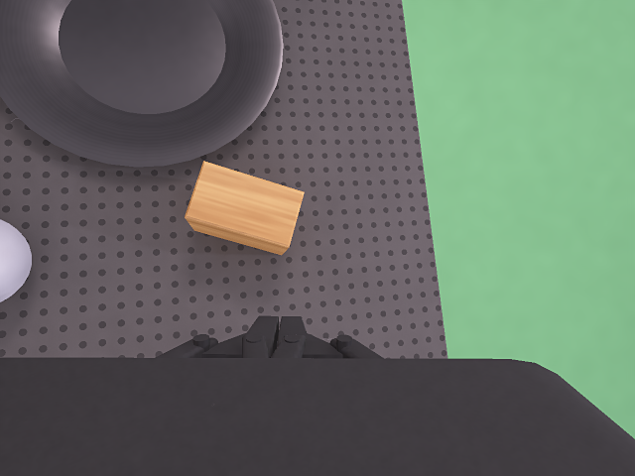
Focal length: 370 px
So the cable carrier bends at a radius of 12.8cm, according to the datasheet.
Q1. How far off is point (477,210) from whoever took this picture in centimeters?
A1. 136.3

